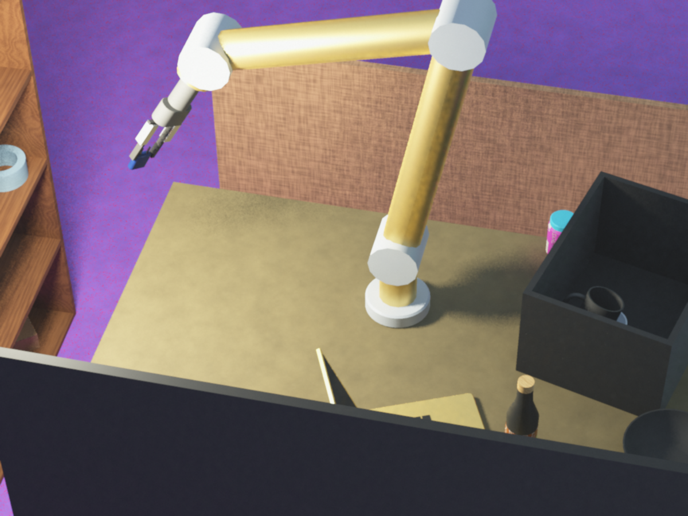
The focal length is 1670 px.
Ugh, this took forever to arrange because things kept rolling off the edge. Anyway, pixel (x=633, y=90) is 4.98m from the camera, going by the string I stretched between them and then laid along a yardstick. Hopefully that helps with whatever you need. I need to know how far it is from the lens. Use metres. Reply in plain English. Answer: According to the information above, 4.98m.
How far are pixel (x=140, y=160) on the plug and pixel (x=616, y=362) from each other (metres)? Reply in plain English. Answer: I get 1.02m.
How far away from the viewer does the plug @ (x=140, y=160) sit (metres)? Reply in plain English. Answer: Depth: 3.36m.
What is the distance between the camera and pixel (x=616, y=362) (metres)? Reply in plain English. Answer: Depth: 3.19m.
